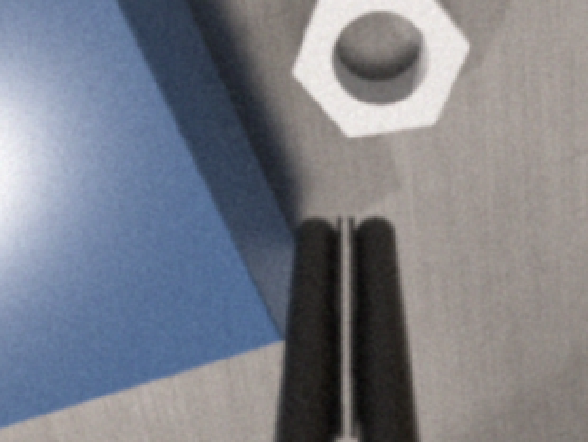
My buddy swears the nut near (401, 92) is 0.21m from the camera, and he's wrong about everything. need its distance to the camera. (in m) 0.193
